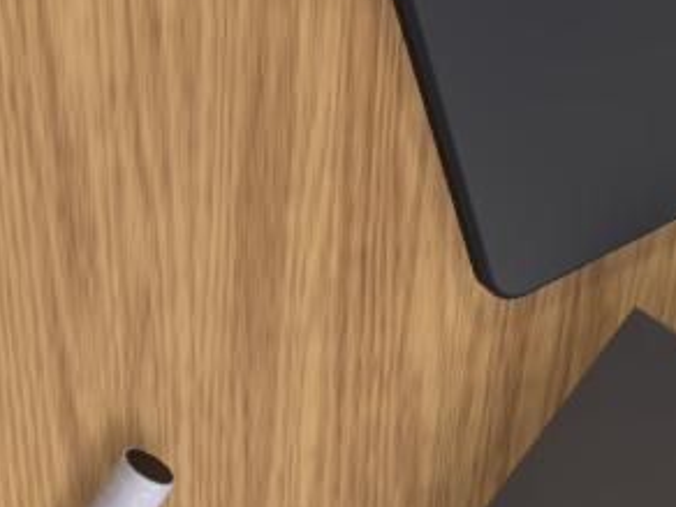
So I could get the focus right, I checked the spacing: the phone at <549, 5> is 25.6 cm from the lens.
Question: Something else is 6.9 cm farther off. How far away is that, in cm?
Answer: 32.5

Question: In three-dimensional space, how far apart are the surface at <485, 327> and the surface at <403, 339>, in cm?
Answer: 2.5

